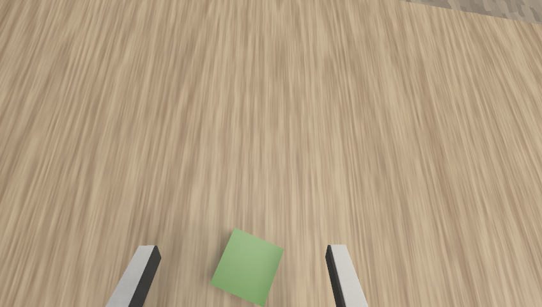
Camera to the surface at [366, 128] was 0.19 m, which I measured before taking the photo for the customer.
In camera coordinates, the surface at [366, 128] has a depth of 0.19 m.
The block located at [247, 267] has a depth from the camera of 0.12 m.
